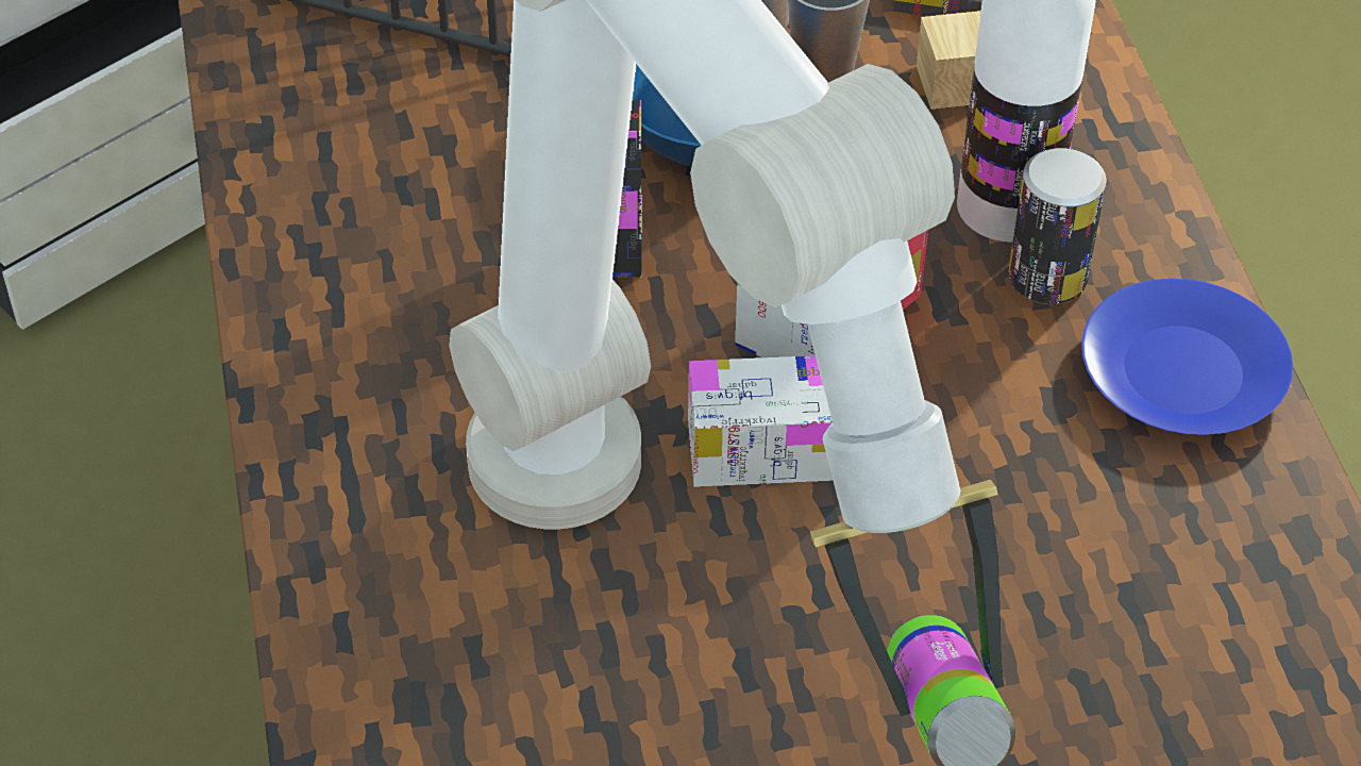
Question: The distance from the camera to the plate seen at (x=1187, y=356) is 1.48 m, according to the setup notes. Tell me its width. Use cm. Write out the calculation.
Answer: Depth ≈ 148.0 cm (from the question)
Edge pixels: (1083, 339), (1292, 373)
Apparent size = √((1292 - 1083)² + (373 - 339)²) = 212 px
Focal length ≈ 2500 px
Actual size = depth · apparent size / focal length = 148.0 · 212 / 2500 = 12.6 cm
